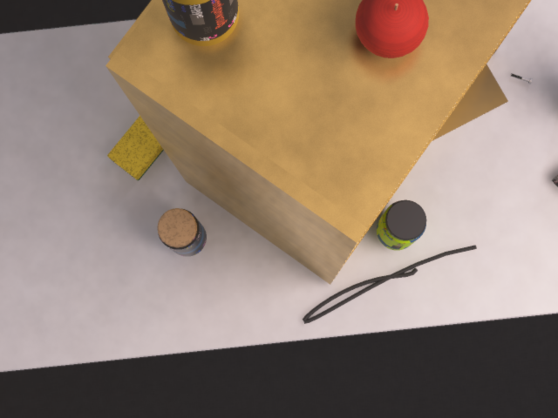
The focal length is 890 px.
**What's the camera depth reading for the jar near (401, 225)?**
It's 1.288 meters away.

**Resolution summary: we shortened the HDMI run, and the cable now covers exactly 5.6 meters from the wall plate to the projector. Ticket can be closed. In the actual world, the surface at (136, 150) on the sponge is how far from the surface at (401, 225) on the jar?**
The distance is about 0.439 meters.

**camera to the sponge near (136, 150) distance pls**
Close to 1.416 meters.

